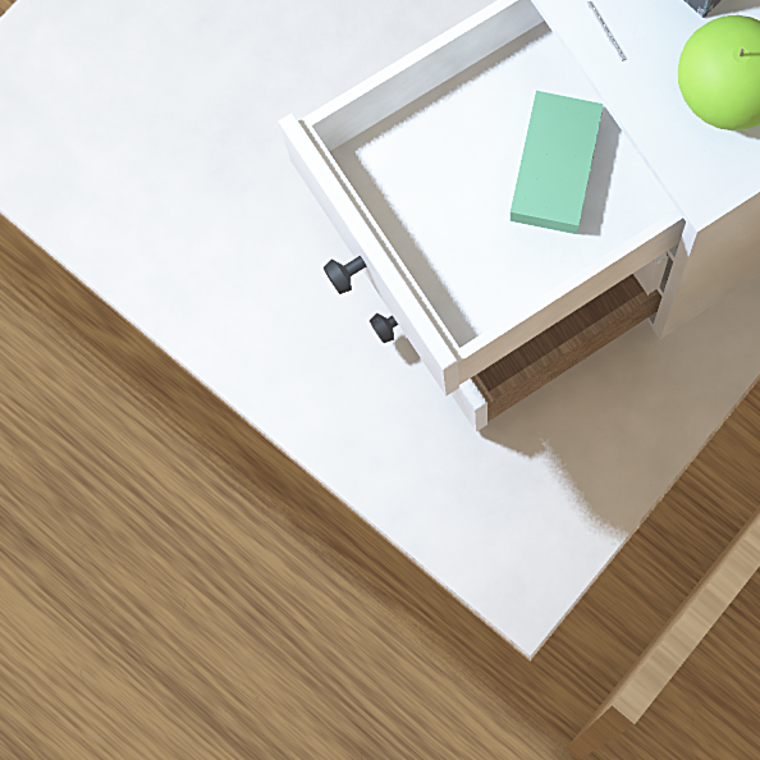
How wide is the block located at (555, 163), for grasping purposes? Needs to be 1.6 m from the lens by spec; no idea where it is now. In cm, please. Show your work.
Distance from the camera ≈ 166.3 cm
Edges: (522, 155), (590, 169)
Size in pixels = sqrt((590 - 522)^2 + (169 - 155)^2) = 69 px
Focal length ≈ 2160 px
Real size = distance from the camera * size in pixels / focal length = 166.3 * 69 / 2160 = 5.3 cm
